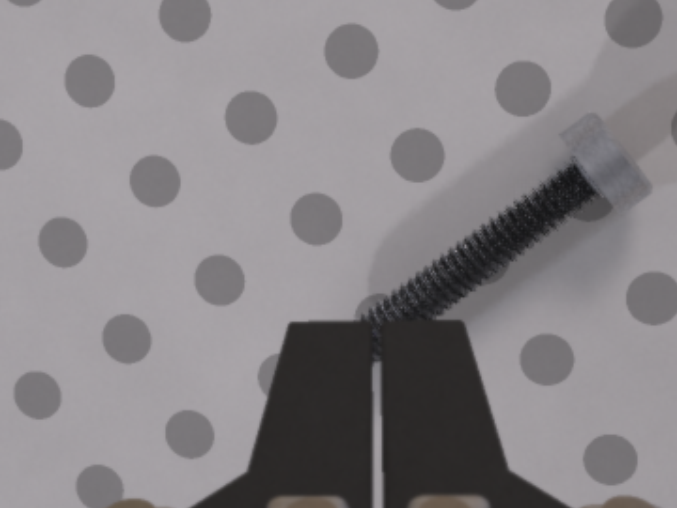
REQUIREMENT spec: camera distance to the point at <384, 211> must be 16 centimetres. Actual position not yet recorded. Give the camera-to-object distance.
around 22.1 centimetres

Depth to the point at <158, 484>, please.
around 23.9 centimetres

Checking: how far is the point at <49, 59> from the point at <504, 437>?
around 12.1 centimetres

